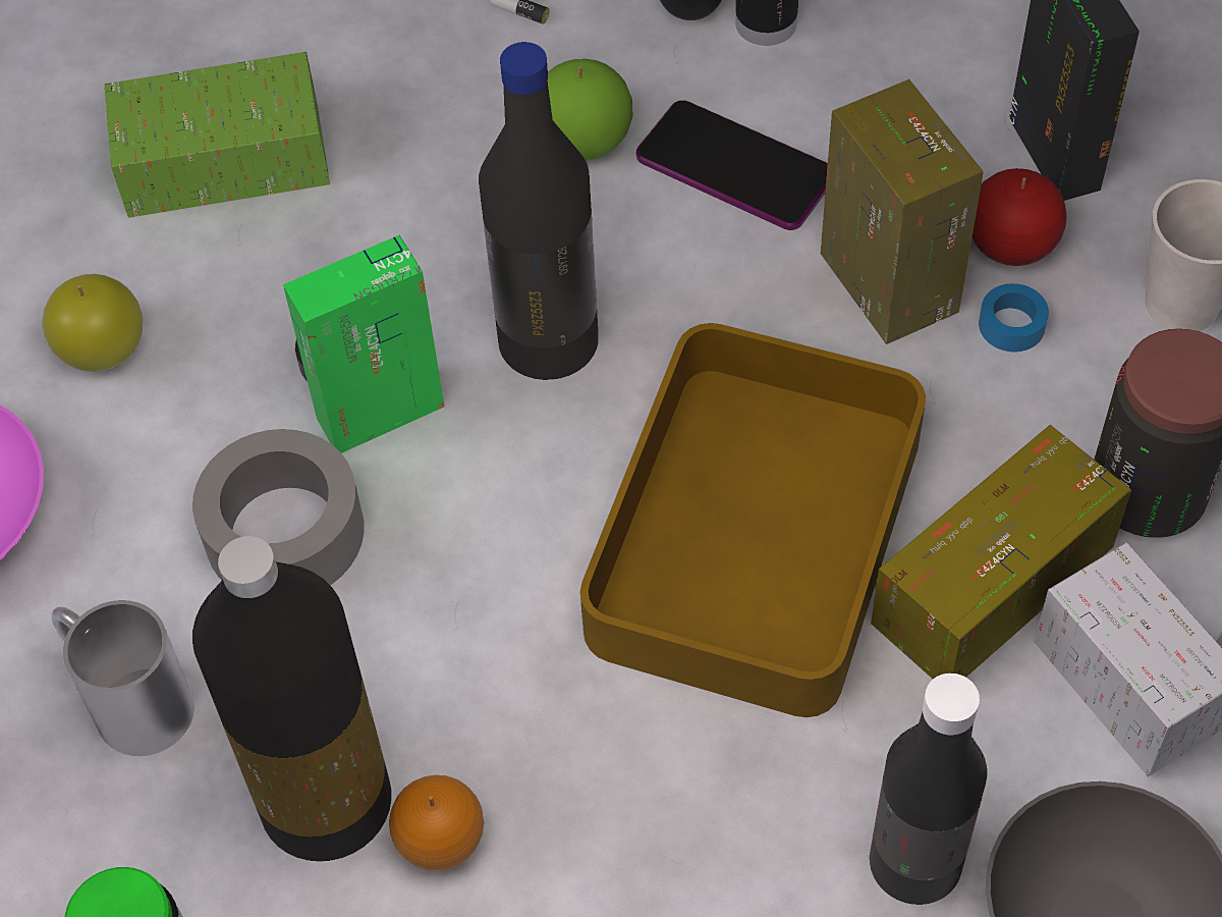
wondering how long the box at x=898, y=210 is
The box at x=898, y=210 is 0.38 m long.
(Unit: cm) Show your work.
Real size ≈ 38.0 cm (your figure)
Answer: 38.0 cm
